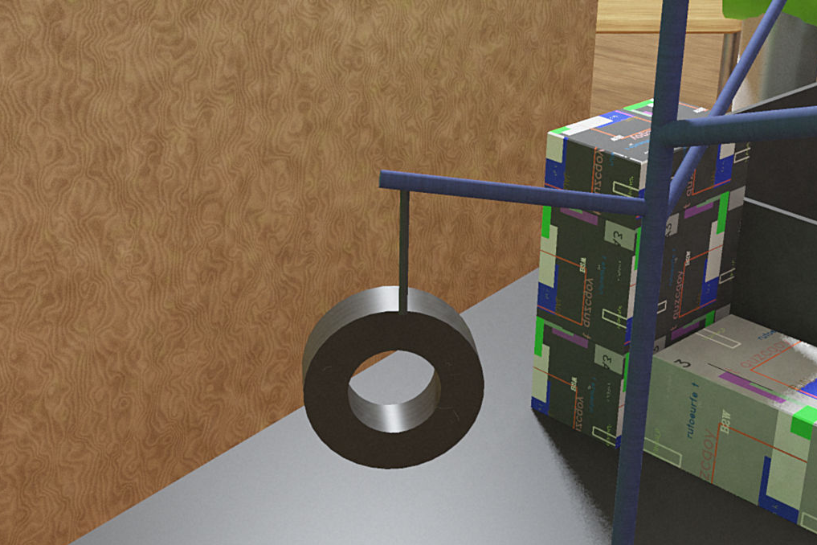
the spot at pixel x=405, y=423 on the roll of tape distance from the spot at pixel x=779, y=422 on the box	27 cm
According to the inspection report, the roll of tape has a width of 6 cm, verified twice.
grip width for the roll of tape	6 cm
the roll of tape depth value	49 cm
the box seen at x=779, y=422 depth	69 cm
